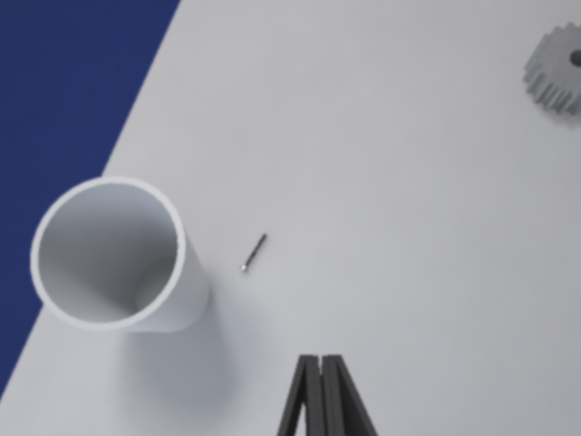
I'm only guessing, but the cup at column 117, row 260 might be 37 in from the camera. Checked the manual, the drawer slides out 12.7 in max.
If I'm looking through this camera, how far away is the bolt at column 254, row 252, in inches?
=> The depth is 12.3 in.
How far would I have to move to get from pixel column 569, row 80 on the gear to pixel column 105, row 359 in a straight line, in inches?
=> I get 12.3 in.
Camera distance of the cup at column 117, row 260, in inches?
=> The depth is 11.3 in.
